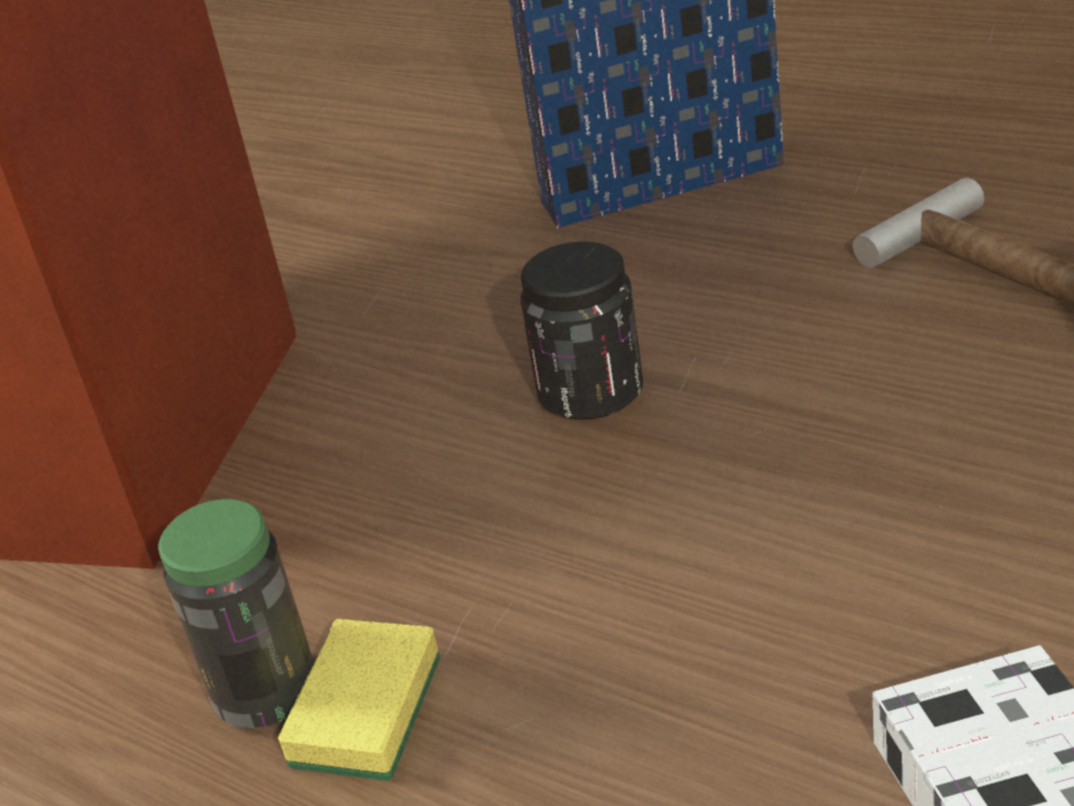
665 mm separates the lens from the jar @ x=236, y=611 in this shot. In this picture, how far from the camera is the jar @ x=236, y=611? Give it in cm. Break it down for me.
Distance from the camera = 66.5 cm (as stated)
So the depth is 66.5 cm.
